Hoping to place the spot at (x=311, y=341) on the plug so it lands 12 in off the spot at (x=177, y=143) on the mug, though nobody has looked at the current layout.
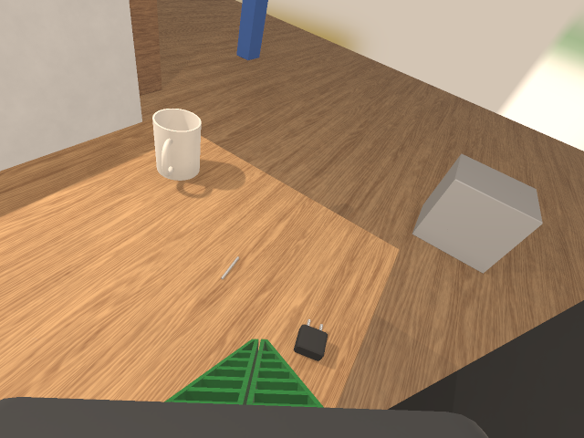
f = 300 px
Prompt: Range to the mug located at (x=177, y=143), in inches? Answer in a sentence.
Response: The mug located at (x=177, y=143) is at a depth of 21 in.

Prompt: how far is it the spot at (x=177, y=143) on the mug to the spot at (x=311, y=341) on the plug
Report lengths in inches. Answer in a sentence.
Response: Going straight from the spot at (x=177, y=143) on the mug to the spot at (x=311, y=341) on the plug covers 15.8 in.

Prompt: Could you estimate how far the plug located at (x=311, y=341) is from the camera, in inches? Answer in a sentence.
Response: The z-distance from the camera to the plug located at (x=311, y=341) is 15.7 in.

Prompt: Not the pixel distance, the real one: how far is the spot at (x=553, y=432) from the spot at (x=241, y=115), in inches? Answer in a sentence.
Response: The 3D distance between the spot at (x=553, y=432) and the spot at (x=241, y=115) comes to 86.4 in.

